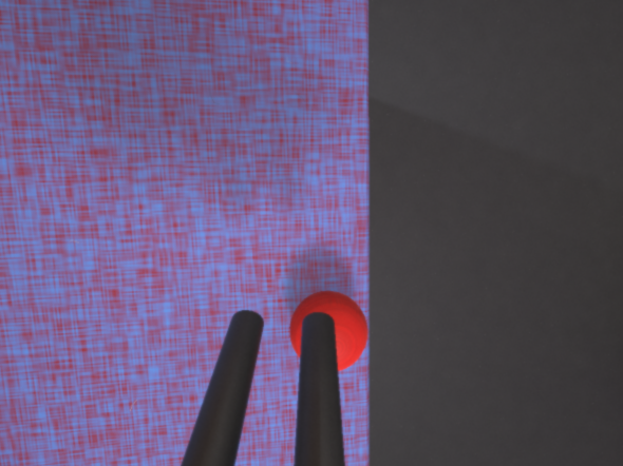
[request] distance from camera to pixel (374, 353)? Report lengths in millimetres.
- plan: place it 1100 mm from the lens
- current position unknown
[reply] 965 mm
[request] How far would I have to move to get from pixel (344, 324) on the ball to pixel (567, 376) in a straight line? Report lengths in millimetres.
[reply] 1346 mm
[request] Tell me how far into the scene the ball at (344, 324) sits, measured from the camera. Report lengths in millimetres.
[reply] 139 mm
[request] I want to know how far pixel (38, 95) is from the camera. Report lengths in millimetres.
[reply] 148 mm
